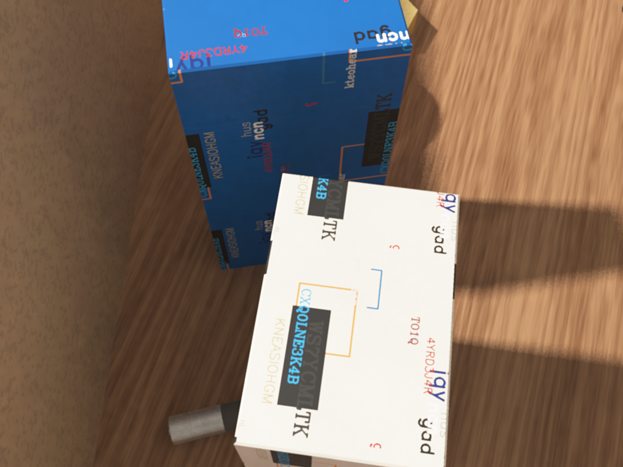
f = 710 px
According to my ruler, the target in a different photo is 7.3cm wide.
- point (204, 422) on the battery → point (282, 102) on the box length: 17.3cm
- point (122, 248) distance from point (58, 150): 11.3cm
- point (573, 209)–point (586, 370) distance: 9.9cm
